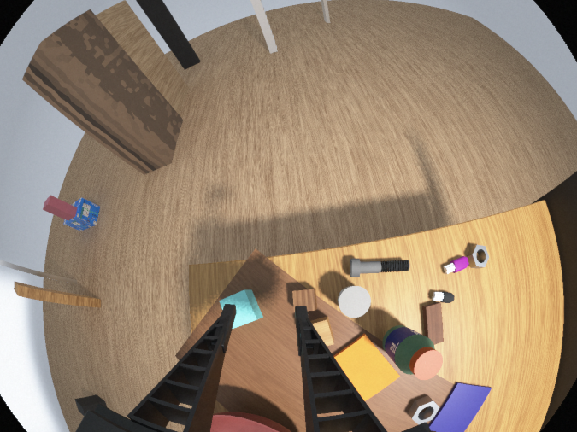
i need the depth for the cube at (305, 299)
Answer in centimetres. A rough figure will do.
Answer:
Maybe 24 centimetres.
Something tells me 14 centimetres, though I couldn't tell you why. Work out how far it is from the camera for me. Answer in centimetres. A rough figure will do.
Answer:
24 centimetres or so.
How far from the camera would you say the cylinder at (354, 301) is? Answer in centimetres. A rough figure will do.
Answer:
20 centimetres from the camera.
